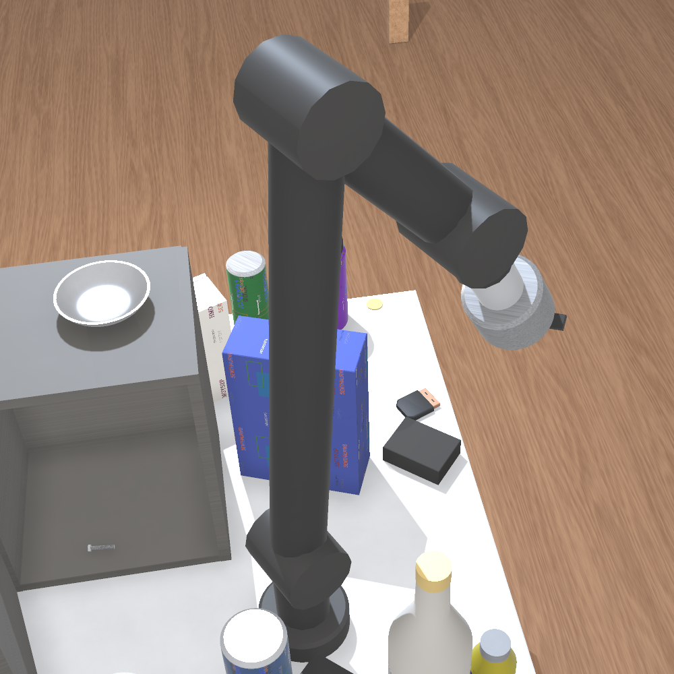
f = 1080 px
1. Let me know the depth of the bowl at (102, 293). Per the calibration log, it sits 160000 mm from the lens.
About 1133 mm, going by the photo. Is 160000 mm a typo?
